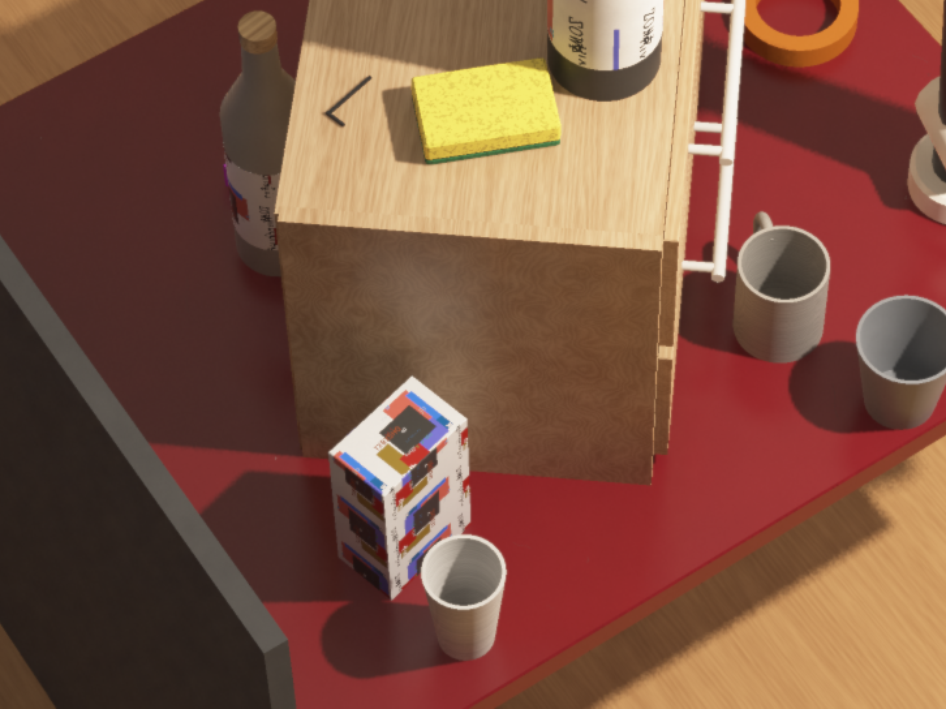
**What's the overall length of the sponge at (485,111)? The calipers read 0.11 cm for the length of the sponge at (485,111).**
It looks closer to 0.11 m, so I'd double-check that 0.11 cm.

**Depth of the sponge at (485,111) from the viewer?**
About 2.73 m

